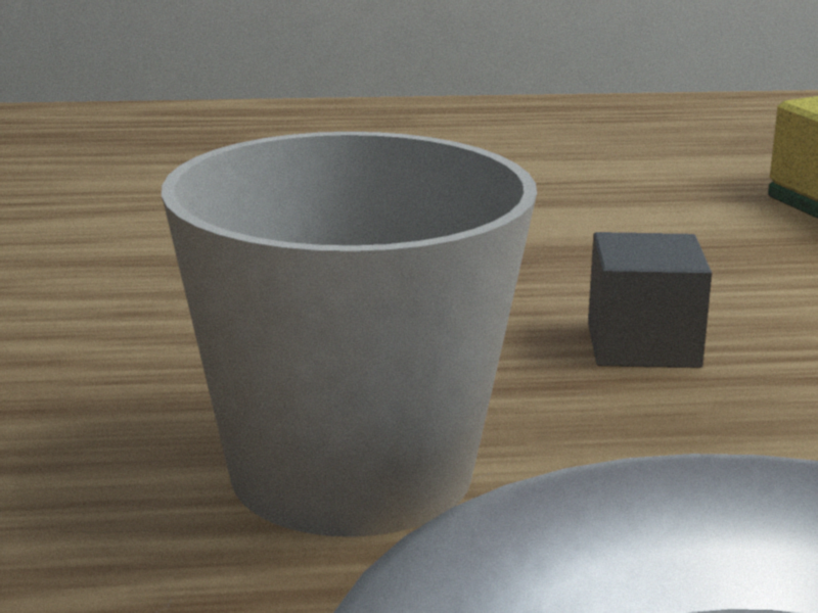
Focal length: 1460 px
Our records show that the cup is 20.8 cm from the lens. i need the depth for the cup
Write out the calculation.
Depth ≈ 20.8 cm (from the question)
No estimate is needed, so the answer is 20.8 cm.
